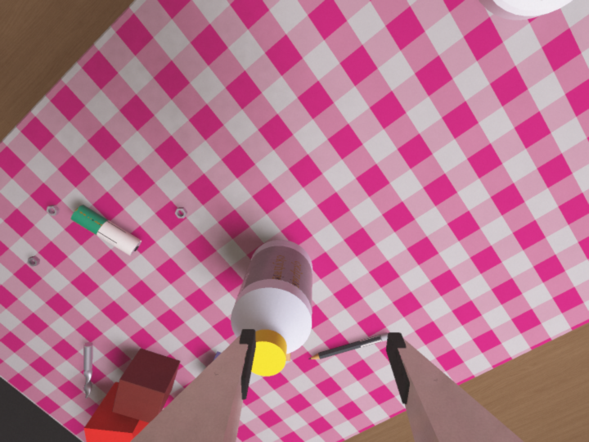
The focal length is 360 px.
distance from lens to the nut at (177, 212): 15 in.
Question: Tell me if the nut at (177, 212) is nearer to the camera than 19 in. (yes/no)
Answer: yes

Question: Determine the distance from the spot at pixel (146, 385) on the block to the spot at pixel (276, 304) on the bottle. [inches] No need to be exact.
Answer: 9

